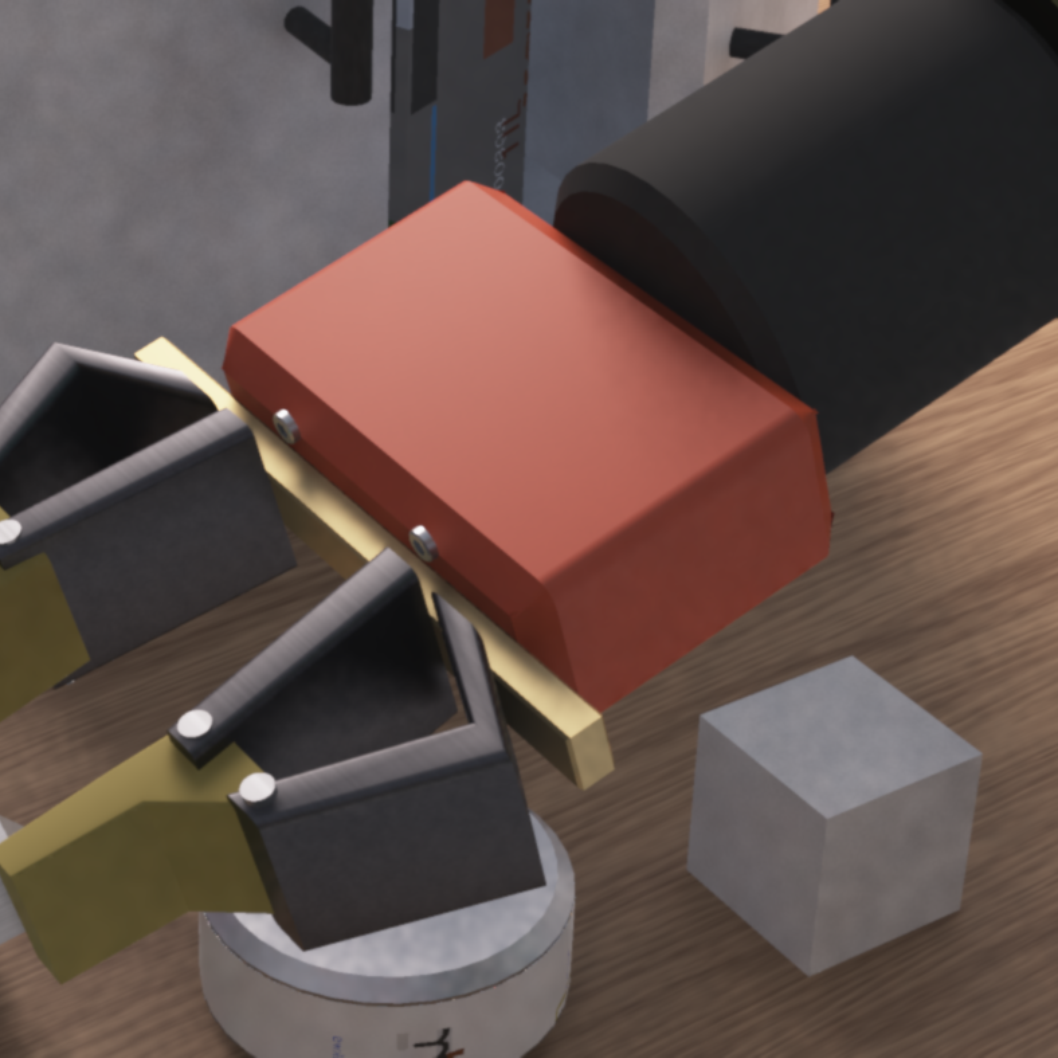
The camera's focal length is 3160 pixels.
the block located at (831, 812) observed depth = 70.9 cm
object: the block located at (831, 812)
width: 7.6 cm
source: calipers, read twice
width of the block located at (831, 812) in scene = 7.6 cm
